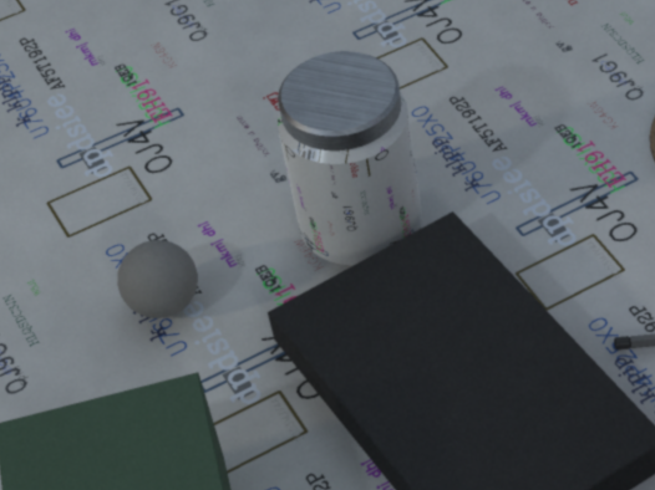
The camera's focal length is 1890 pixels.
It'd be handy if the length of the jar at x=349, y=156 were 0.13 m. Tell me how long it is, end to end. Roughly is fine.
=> Probably 0.11 m.
